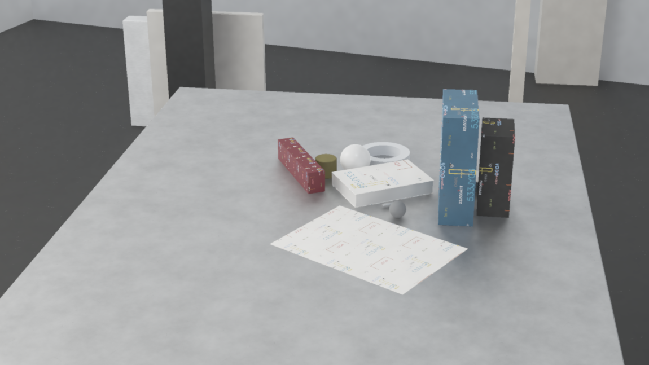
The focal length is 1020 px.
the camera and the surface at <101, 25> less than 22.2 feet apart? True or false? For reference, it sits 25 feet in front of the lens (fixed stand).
False.
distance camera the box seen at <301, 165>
8.9 feet.
